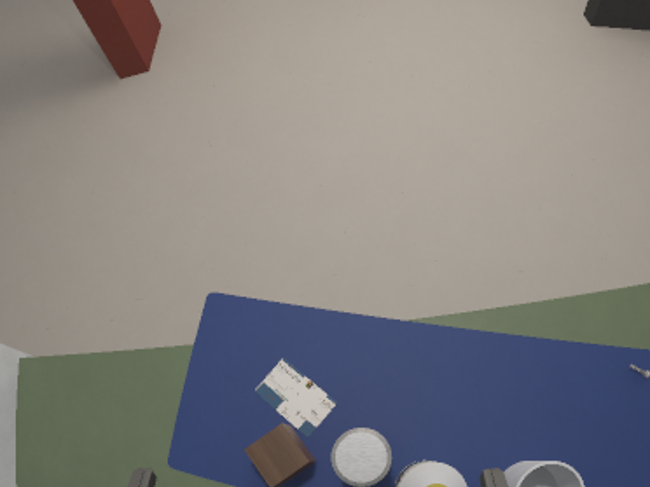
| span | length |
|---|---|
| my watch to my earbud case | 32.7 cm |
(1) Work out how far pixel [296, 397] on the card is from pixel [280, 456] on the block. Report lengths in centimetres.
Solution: Approximately 8.7 cm
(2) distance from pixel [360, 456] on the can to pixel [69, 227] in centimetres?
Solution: Approximately 178.7 cm
